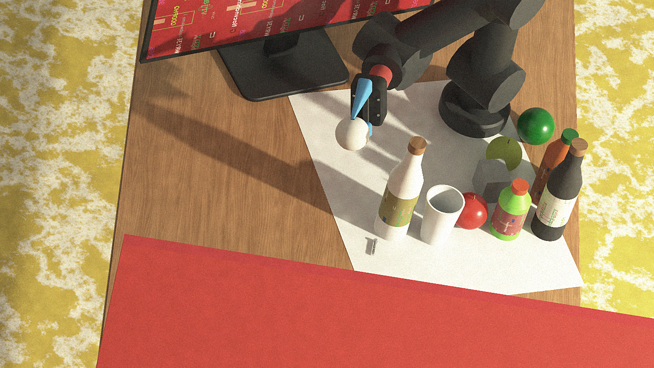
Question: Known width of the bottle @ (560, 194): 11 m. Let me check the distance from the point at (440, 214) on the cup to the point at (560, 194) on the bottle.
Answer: About 0.22 m.

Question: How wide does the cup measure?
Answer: About 0.06 m.

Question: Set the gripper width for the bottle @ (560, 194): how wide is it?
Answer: It looks closer to 0.06 m, so I'd double-check that 11 m.

